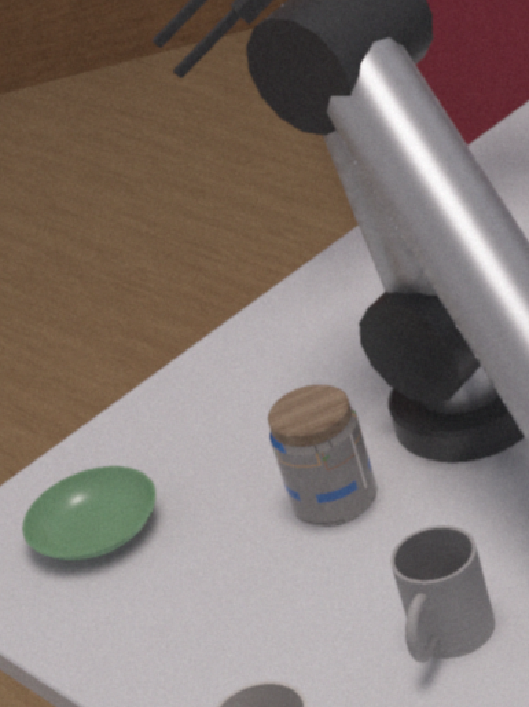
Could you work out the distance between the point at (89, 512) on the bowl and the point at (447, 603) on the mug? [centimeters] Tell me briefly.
Looks like 43 centimetres.
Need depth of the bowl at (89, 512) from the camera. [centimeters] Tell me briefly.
188 centimetres from the camera.
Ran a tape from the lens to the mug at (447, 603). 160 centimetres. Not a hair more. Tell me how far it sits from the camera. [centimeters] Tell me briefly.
Depth: 160 centimetres.
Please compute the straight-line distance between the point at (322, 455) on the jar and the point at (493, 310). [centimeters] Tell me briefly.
Straight line: 26 centimetres.
